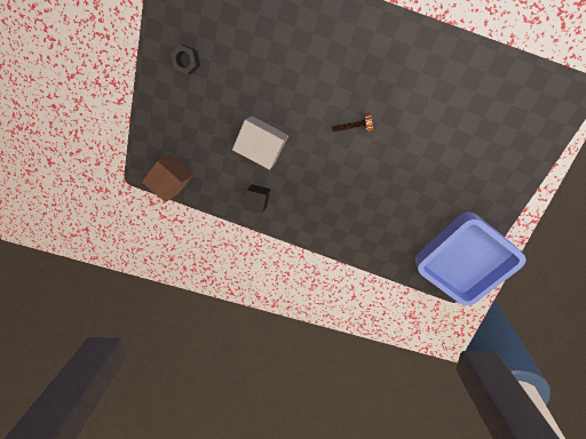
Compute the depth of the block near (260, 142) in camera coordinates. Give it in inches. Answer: Approx. 14.6in.
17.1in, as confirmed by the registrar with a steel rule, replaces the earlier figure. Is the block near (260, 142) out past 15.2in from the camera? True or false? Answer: True.
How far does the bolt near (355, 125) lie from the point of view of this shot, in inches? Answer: Approx. 17in.
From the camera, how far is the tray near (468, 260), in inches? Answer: Approx. 19.4in.
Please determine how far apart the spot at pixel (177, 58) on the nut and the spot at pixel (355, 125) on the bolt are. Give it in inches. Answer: Approx. 9.5in.
